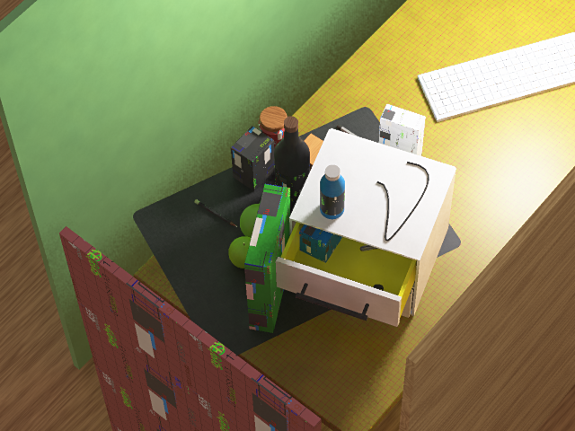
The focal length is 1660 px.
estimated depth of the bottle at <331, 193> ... 3.3m
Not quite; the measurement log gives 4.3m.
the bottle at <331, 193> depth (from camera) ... 4.3m
